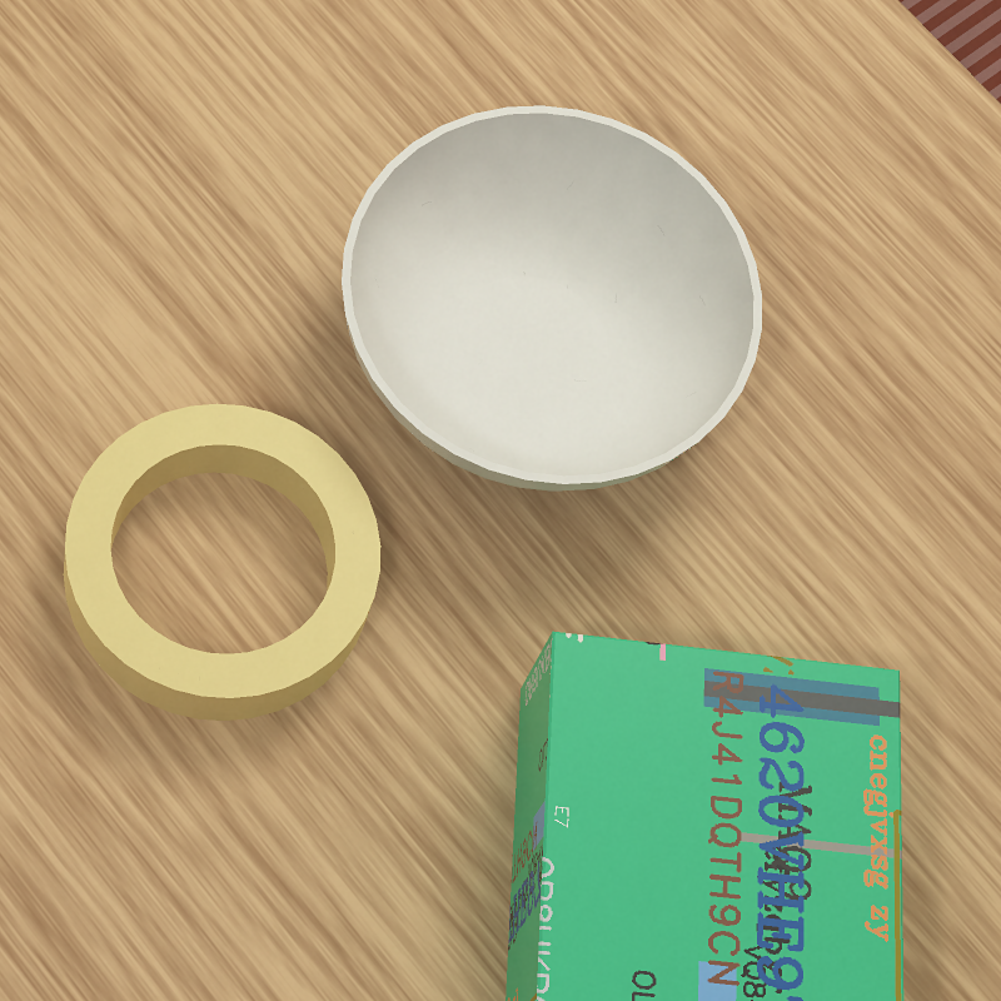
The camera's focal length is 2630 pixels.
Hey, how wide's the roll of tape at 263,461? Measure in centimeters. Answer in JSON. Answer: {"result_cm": 10.6}
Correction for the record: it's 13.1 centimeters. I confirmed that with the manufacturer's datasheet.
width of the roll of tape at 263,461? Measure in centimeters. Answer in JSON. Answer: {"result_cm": 13.1}
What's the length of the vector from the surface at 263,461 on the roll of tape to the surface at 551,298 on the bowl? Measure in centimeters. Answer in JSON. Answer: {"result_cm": 16.1}
